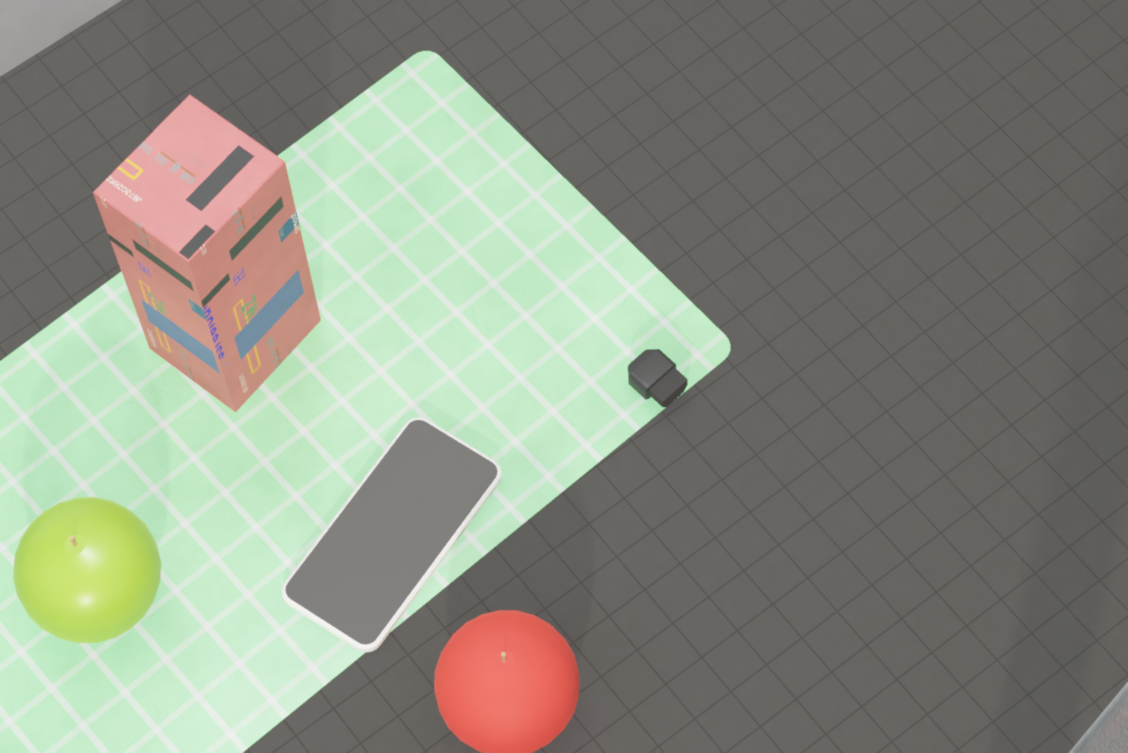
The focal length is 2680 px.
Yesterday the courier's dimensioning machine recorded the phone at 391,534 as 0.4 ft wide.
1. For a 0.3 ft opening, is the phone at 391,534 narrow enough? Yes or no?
No.
